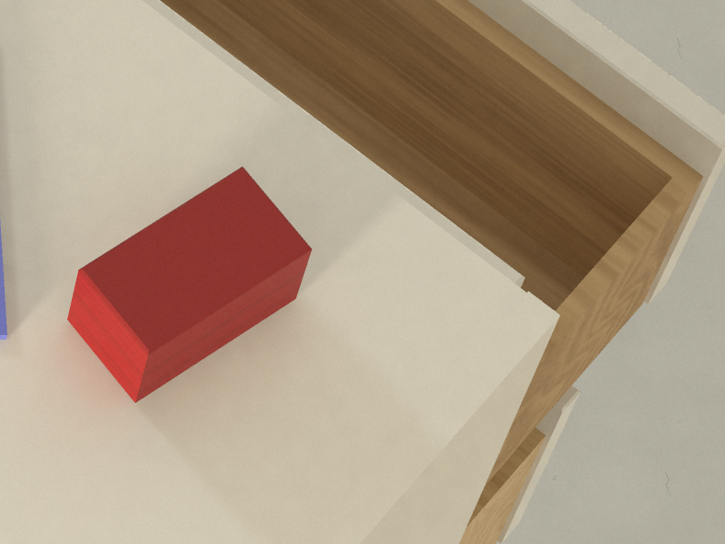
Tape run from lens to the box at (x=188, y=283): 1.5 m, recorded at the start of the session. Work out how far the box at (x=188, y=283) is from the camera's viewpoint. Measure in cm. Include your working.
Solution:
Distance from the camera: about 150.0 cm (as stated)
There's nothing to calculate: the depth is 150.0 cm.
